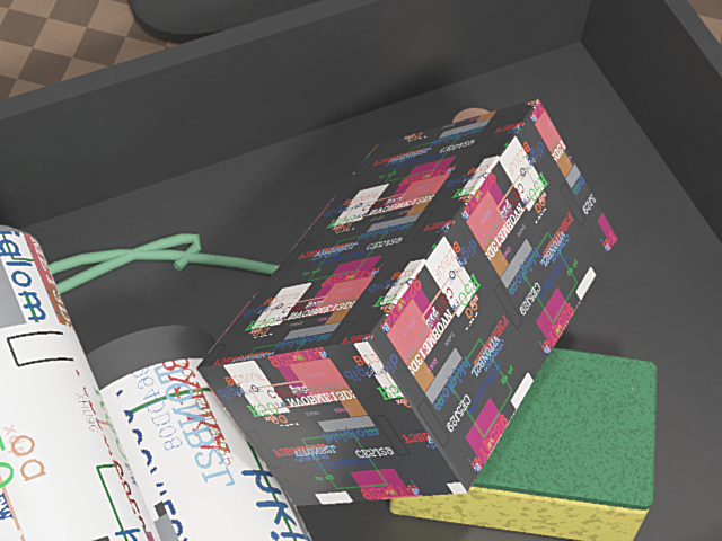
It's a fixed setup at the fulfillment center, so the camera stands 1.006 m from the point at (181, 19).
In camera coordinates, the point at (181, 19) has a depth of 1.006 m.
